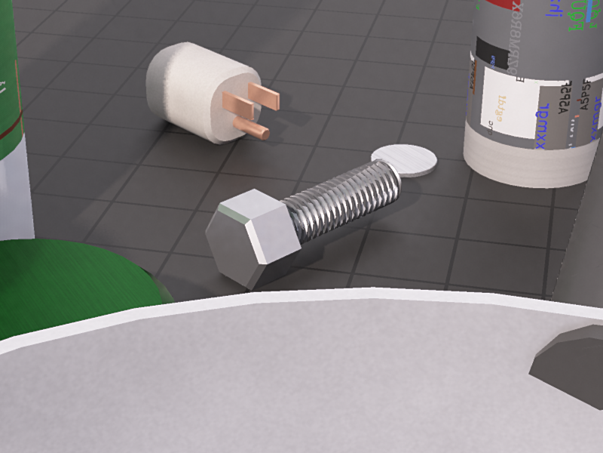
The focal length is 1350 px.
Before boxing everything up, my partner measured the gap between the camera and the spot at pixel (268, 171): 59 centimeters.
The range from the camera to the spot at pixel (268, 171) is 59 centimeters.
